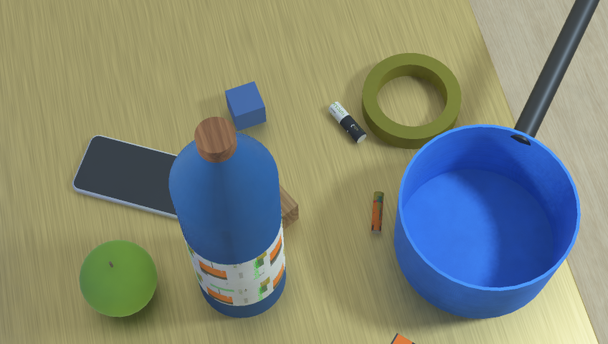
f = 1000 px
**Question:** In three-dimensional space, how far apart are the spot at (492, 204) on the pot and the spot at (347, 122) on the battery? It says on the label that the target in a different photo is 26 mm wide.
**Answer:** 175 mm.

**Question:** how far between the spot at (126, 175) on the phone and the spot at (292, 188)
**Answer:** 174 mm.

